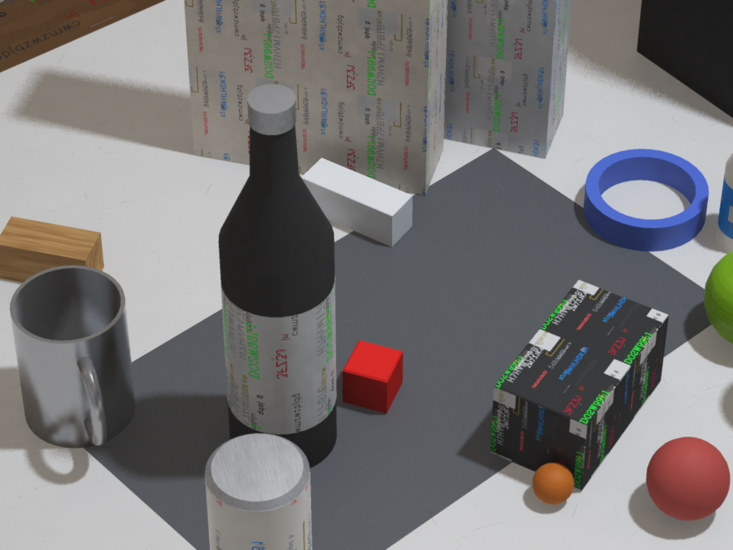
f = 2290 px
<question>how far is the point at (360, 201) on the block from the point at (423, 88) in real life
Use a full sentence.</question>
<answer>In the real scene, the point at (360, 201) on the block and the point at (423, 88) are separated by 0.1 m, point to point.</answer>
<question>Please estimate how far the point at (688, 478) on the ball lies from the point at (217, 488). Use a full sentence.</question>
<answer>The direct distance between the point at (688, 478) on the ball and the point at (217, 488) works out to 0.32 m.</answer>
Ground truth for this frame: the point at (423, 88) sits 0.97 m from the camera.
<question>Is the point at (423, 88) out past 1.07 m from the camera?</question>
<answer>No</answer>
